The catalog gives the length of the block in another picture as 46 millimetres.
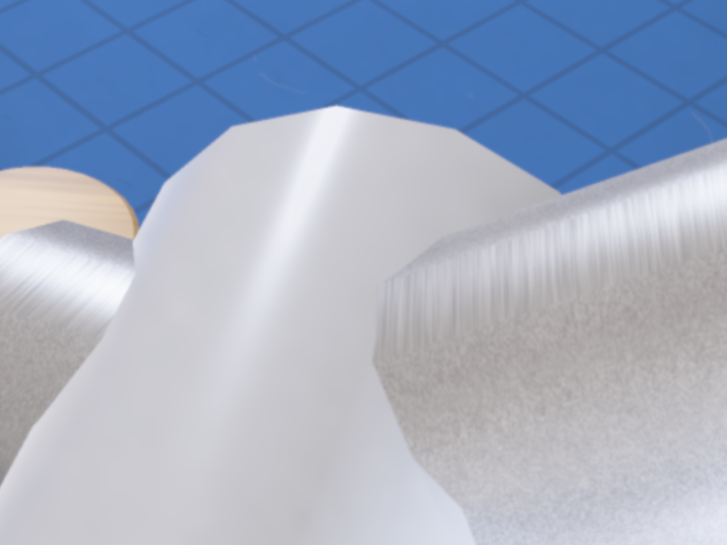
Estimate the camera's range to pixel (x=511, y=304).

Approx. 331 millimetres.

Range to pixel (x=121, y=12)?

Approx. 981 millimetres.

